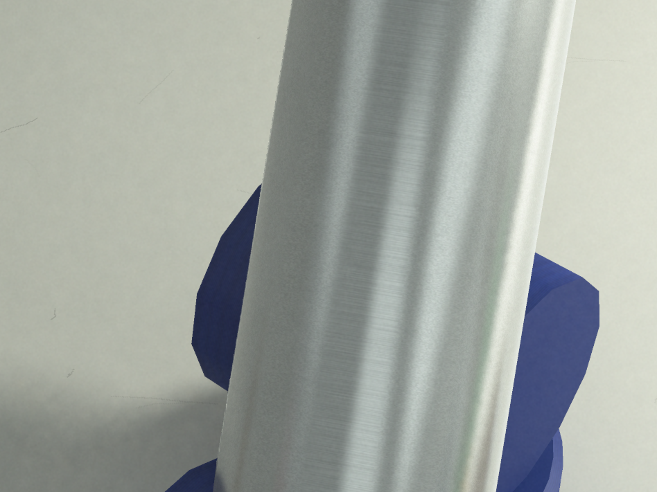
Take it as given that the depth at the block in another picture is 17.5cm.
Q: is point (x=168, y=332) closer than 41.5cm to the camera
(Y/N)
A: N
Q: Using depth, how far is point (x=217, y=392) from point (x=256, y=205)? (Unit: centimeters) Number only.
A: 14.3
